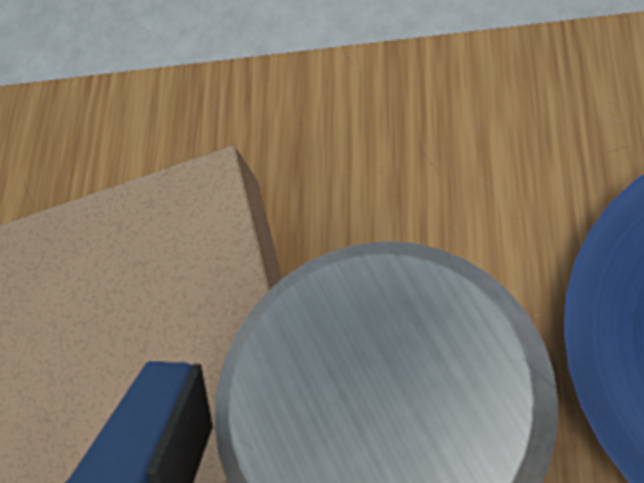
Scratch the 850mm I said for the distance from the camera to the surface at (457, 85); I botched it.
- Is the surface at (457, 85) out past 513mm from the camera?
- Nope
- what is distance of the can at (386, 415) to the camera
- 82mm
